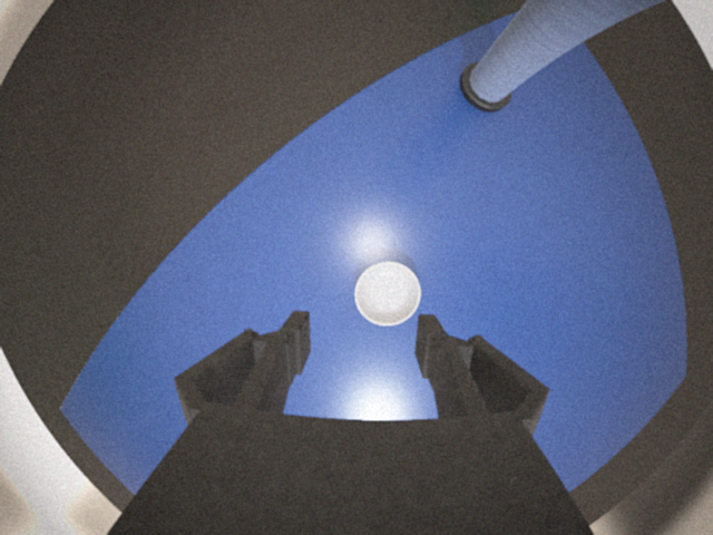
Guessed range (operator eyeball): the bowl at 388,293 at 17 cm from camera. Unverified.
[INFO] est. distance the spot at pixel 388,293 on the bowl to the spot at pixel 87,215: 200 cm
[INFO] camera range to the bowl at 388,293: 45 cm
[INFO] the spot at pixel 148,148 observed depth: 122 cm
